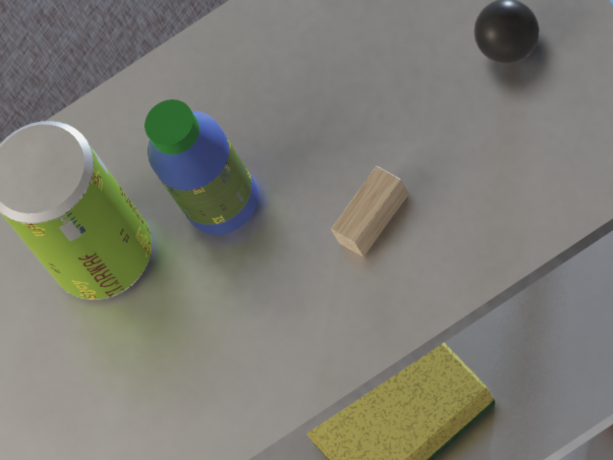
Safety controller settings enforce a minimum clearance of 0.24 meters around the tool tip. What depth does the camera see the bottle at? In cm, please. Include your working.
Actual size: about 4.7 cm
Edges: (166, 187), (231, 143)
Apparent size = sqrt((231 - 166)^2 + (187 - 143)^2) = 78 px
Focal length: about 3580 px
Depth = focal length * actual size / apparent size = 3580 * 4.7 / 78 = 215.7 cm
